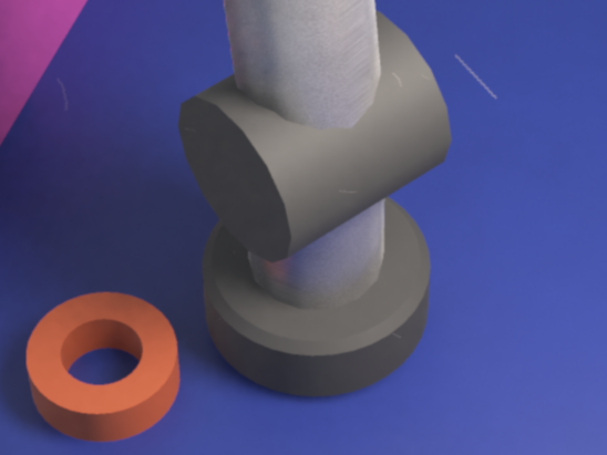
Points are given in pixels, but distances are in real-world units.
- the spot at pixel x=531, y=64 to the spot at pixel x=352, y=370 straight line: 0.198 m
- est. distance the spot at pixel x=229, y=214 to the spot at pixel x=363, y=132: 0.066 m
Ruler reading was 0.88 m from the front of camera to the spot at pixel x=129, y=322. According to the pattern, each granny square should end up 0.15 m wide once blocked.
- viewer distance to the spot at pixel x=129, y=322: 0.88 m
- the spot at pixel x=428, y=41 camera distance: 0.999 m
